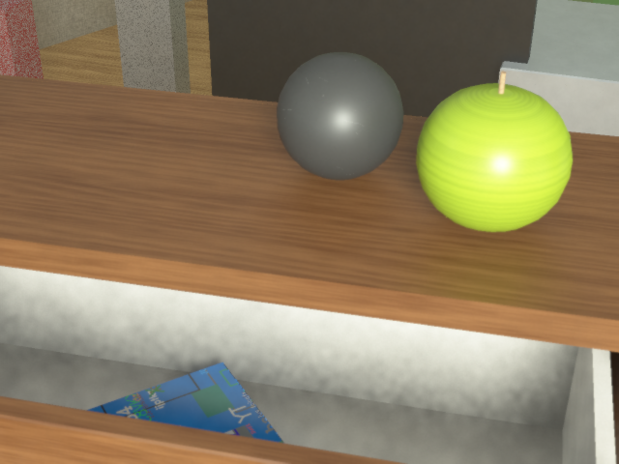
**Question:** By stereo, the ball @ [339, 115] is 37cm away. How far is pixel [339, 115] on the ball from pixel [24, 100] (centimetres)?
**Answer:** 18cm

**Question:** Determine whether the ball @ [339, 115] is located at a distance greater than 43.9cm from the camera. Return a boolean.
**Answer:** false

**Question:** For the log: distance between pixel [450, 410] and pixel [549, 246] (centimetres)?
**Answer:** 11.8cm

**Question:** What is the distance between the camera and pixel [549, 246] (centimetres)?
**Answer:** 36.2cm

